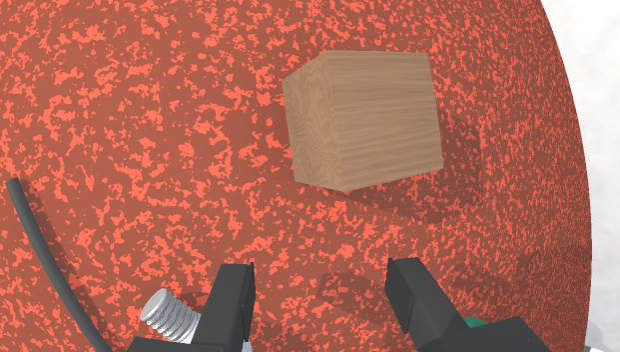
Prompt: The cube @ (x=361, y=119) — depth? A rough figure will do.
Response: 10 centimetres.

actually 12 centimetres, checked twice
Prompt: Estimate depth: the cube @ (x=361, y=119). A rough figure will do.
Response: 12 centimetres.

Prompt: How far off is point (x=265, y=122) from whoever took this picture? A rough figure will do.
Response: 16 centimetres.

